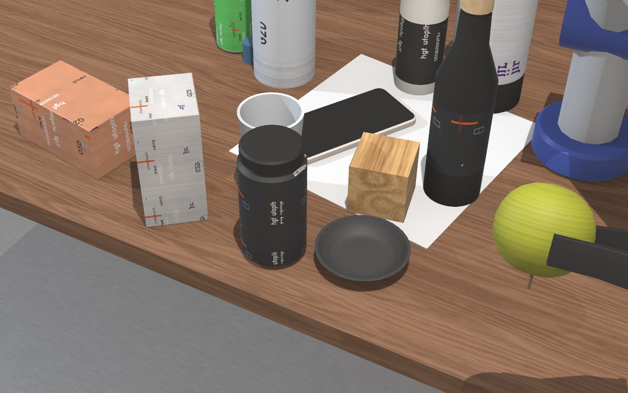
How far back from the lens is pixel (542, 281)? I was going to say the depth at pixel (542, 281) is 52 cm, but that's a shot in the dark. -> 87 cm
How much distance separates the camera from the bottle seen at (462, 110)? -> 87.2 cm
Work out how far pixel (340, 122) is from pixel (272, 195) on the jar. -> 25.4 cm
